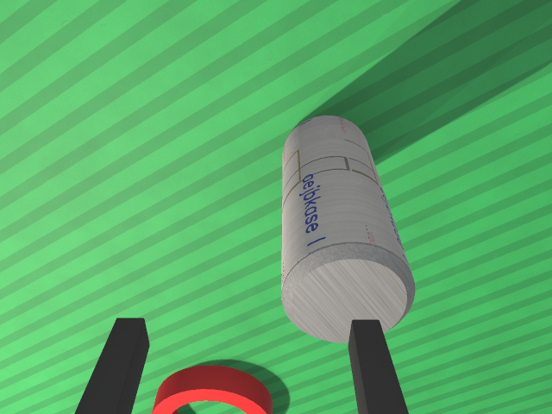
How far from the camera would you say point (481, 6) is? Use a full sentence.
Point (481, 6) has a depth from the camera of 253 mm.

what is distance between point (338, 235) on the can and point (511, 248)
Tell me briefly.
Straight-line distance, point (338, 235) on the can to point (511, 248): 213 mm.

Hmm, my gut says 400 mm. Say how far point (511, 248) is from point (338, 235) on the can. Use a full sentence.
Going straight from point (338, 235) on the can to point (511, 248) covers 213 mm.

